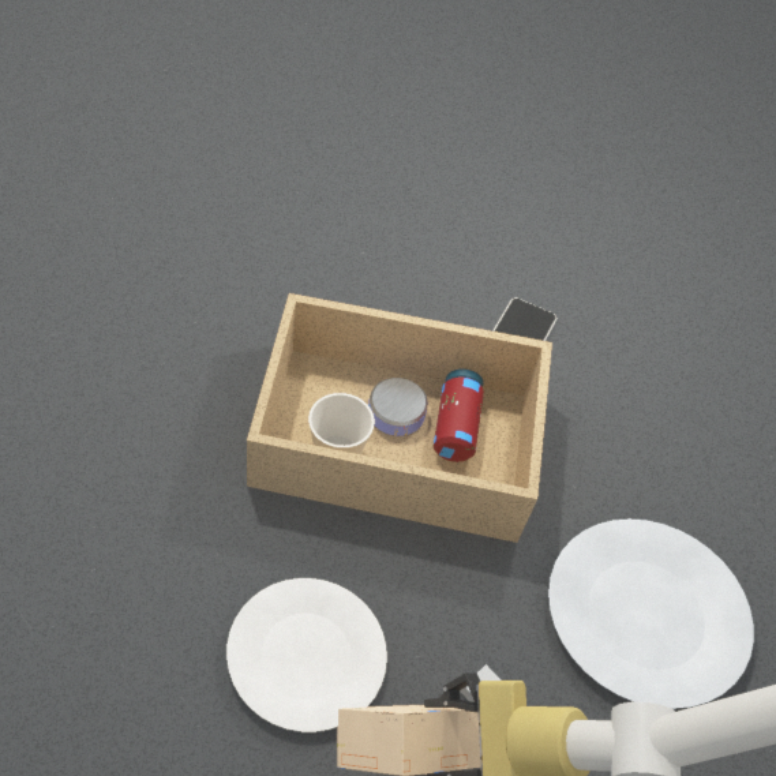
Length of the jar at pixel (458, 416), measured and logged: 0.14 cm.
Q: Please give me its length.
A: It looks closer to 0.14 m, so I'd double-check that 0.14 cm.
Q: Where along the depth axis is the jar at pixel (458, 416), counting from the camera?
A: Approx. 1.47 m
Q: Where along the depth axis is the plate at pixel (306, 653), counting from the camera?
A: Approx. 1.33 m
